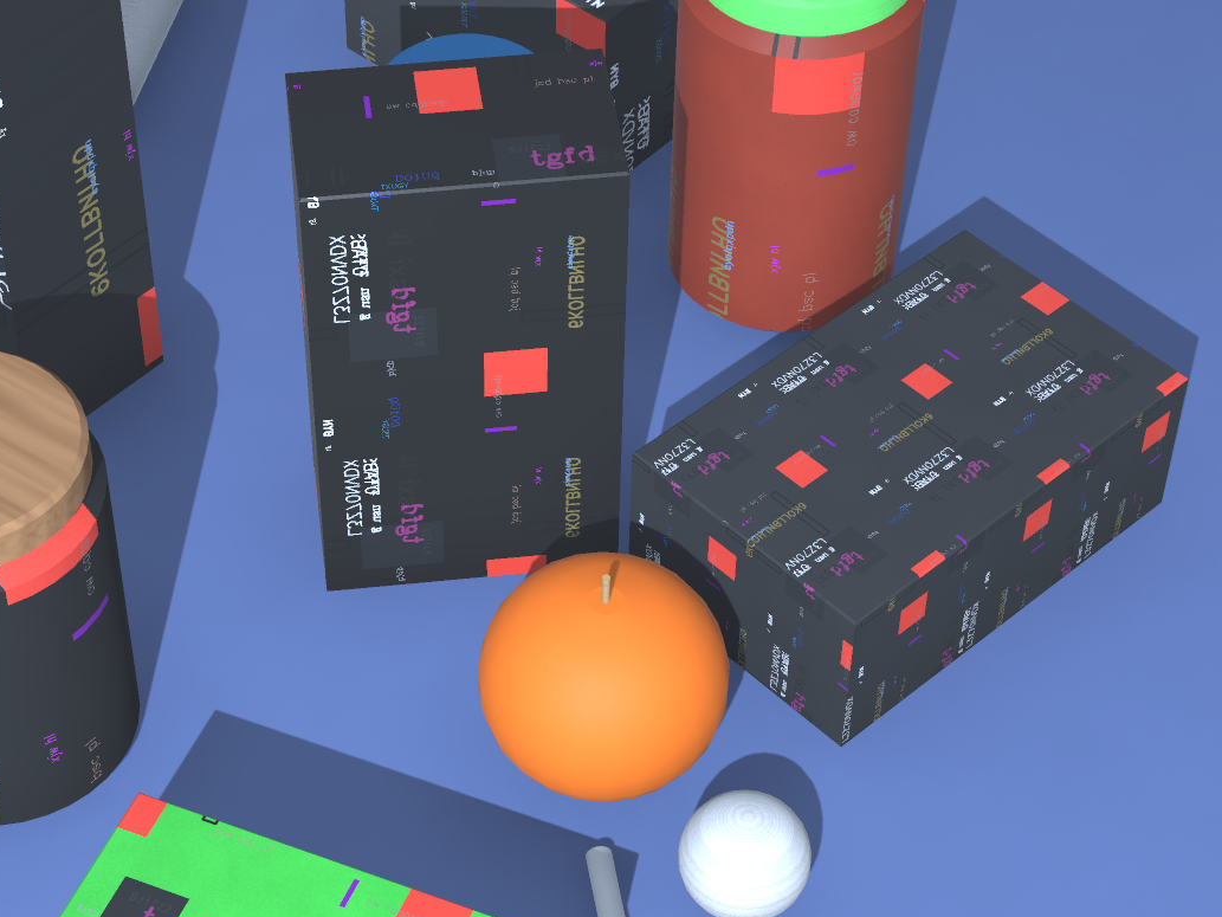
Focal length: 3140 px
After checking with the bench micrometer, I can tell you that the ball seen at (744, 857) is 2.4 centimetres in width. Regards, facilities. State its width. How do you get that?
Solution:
True span = 2.4 cm (your figure)
No estimate is needed, so the answer is 2.4 cm.
